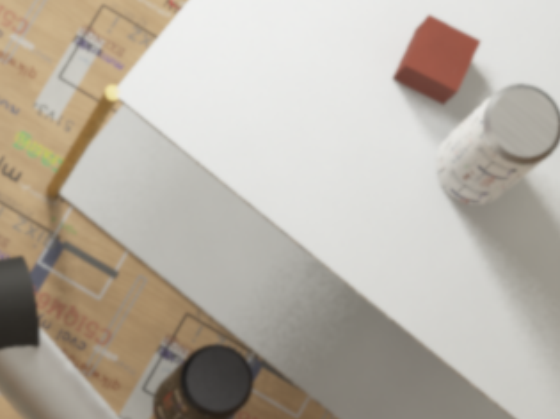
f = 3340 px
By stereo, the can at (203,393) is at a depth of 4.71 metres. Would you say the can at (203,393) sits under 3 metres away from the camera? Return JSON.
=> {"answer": false}
